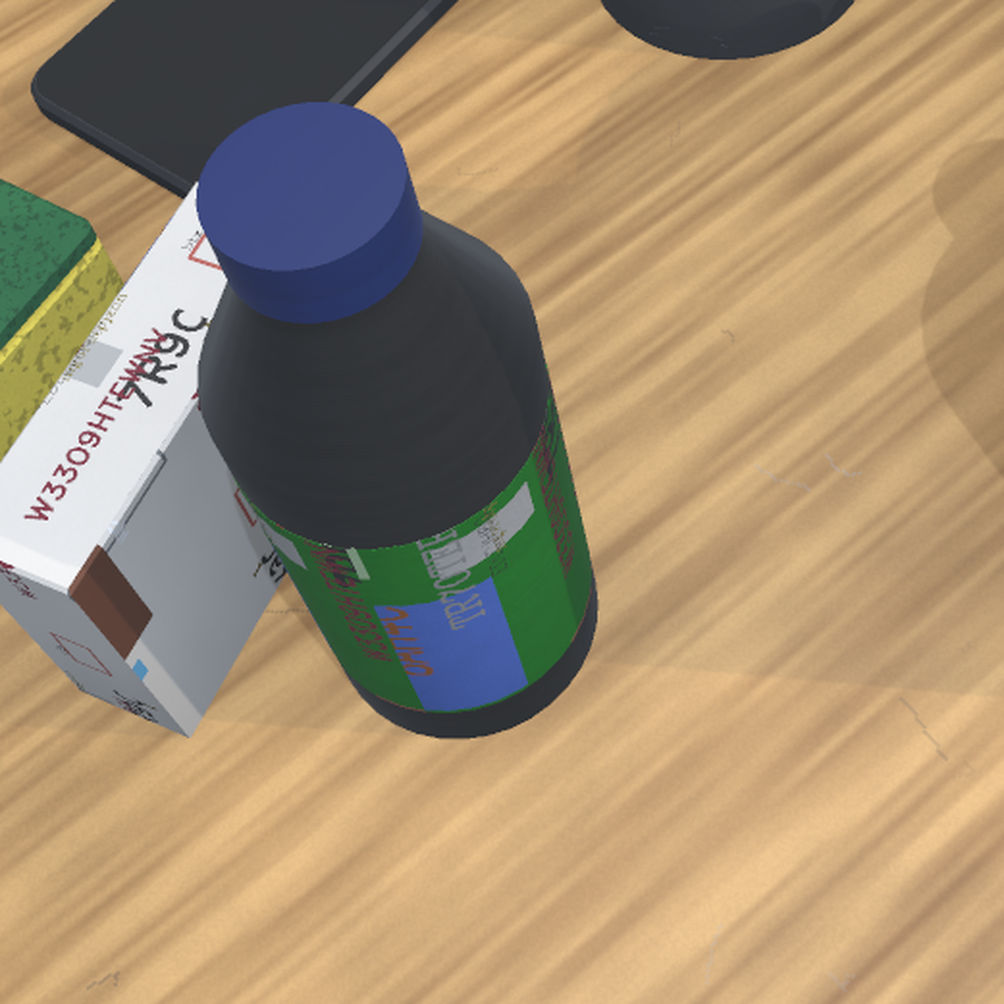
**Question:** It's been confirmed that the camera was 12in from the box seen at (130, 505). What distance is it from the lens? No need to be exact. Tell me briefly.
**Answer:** The camera depth at the box seen at (130, 505) is 12in.

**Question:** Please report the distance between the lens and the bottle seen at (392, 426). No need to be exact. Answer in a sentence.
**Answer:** Measured from the camera, the bottle seen at (392, 426) is 10in away.

